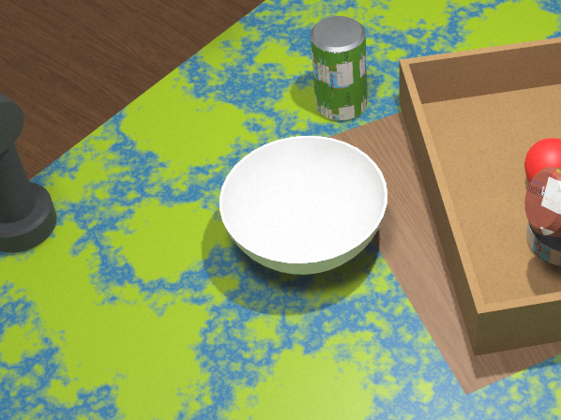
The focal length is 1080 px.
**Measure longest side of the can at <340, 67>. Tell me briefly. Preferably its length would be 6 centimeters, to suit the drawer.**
Maybe 13 centimeters.

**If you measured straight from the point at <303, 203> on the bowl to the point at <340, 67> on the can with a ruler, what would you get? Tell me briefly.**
About 17 centimeters, straight-line.

